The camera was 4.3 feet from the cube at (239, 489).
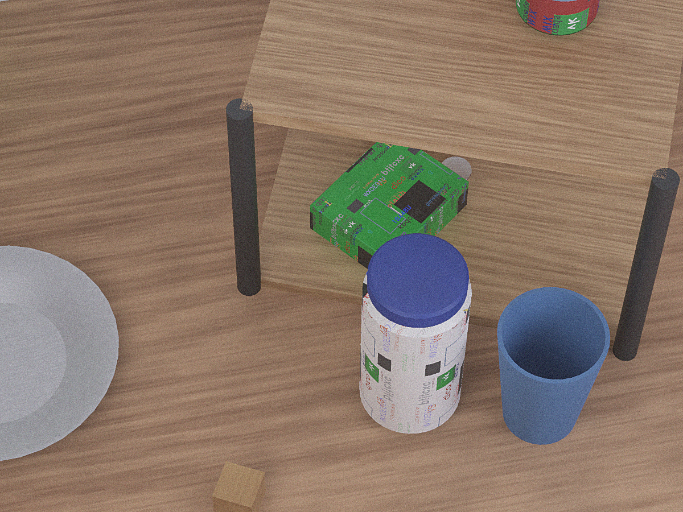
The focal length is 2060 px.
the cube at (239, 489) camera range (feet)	4.3
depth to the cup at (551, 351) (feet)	4.4
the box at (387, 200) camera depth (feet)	4.7
